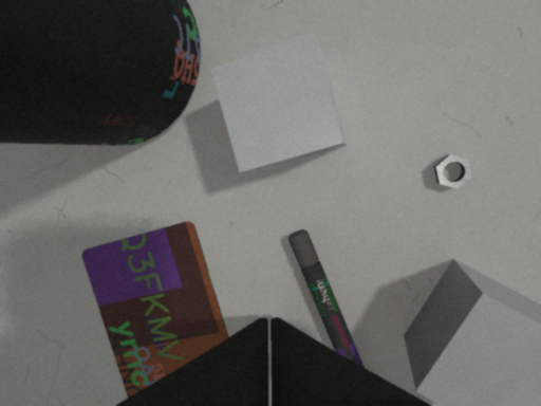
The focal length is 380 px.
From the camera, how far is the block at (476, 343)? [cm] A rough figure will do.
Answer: 10cm
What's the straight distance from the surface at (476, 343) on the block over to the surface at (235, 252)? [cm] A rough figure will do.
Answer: 8cm
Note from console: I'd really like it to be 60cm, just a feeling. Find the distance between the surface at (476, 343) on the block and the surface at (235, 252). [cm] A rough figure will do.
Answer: 8cm
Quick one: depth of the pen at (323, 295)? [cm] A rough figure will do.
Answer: 13cm
